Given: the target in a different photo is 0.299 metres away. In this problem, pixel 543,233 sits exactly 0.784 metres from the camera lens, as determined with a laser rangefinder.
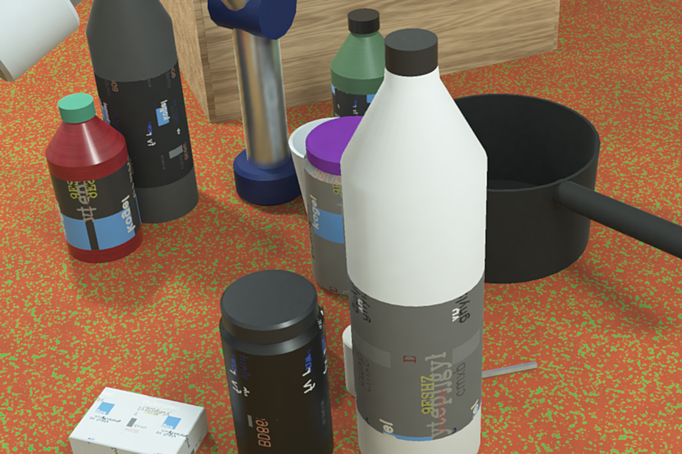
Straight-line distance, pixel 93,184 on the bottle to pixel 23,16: 0.252 metres.
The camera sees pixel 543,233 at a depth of 0.784 metres.
